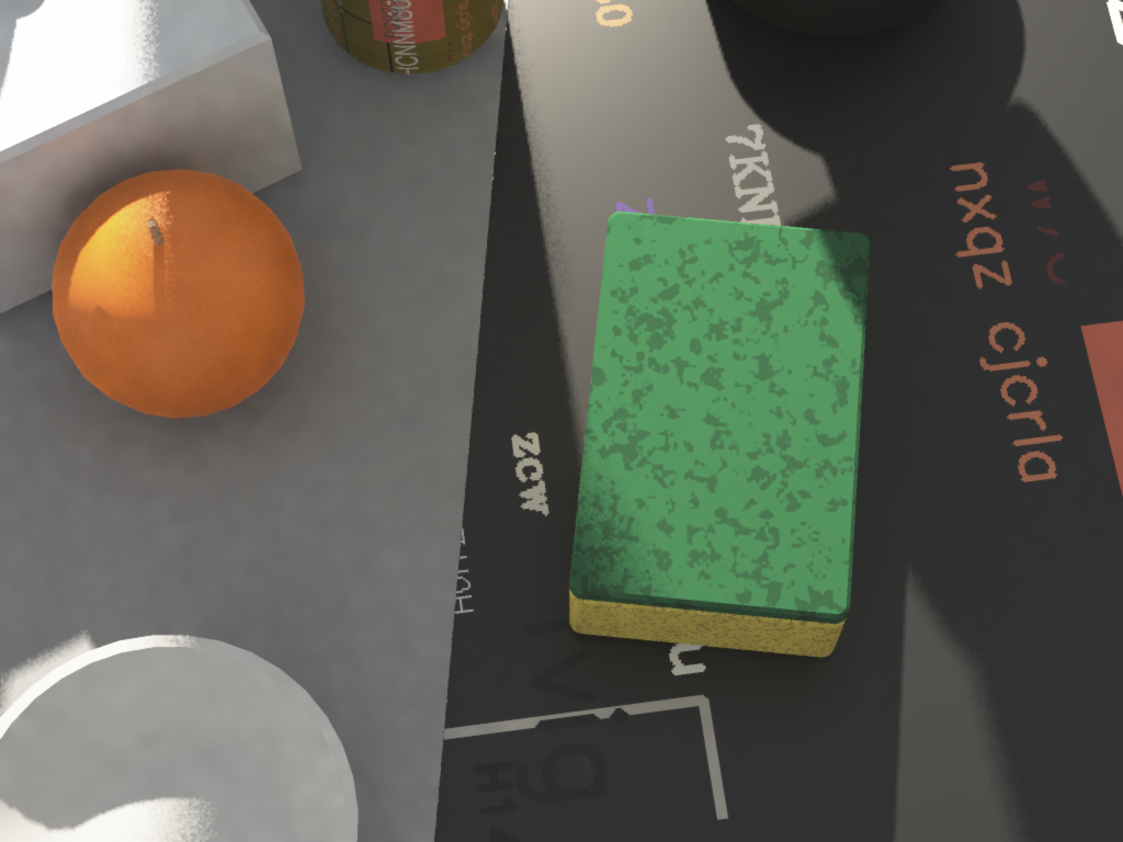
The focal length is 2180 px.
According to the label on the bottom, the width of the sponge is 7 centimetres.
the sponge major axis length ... 11 centimetres
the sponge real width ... 7 centimetres
